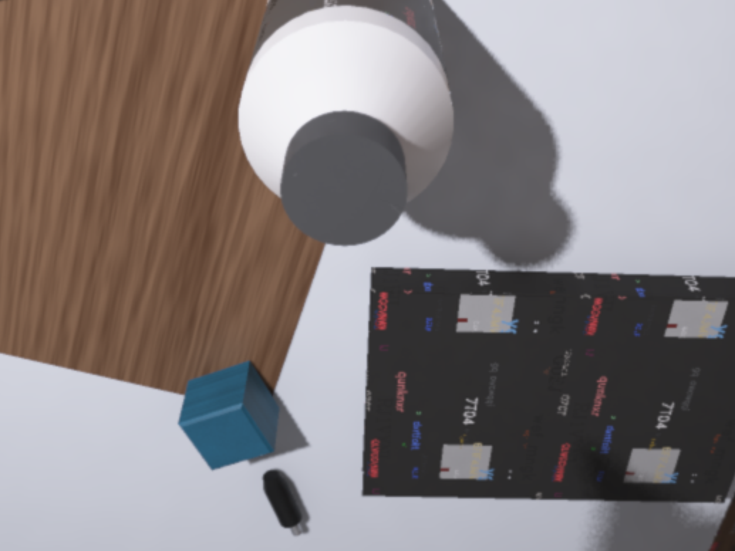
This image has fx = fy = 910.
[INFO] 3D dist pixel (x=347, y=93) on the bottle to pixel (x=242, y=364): 19.8 cm
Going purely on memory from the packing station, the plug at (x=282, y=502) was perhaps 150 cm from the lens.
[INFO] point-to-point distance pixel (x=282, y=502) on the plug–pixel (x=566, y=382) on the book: 14.7 cm
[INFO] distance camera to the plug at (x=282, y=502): 42.9 cm
